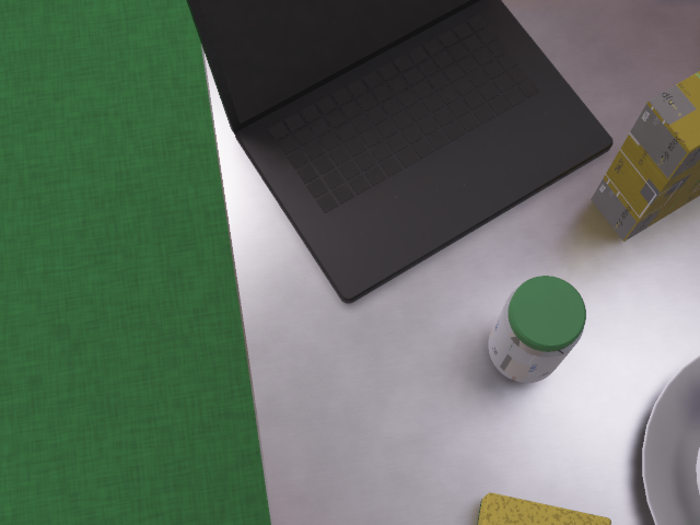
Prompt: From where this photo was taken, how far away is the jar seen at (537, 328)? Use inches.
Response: 31.7

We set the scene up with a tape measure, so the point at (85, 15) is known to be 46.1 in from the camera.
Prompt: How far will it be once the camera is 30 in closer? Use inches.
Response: 16.1

